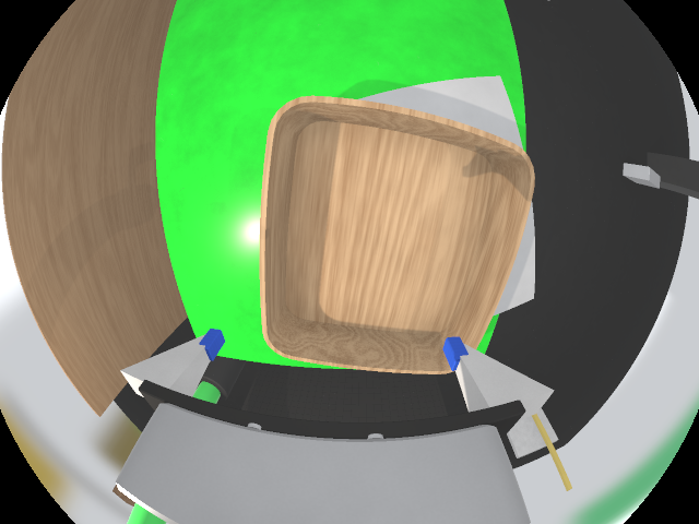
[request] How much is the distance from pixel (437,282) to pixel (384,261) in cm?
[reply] About 8.4 centimeters.
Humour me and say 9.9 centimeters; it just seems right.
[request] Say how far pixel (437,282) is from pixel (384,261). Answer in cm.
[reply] About 8.4 centimeters.
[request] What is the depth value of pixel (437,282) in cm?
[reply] About 32.1 centimeters.
